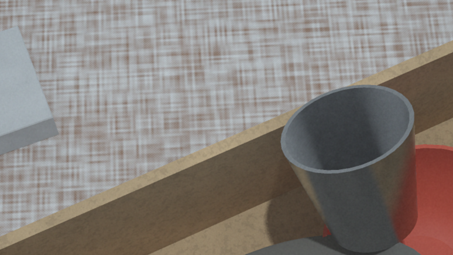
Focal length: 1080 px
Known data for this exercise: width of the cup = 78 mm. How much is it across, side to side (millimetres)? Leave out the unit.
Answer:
78
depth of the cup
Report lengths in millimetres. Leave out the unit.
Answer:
737
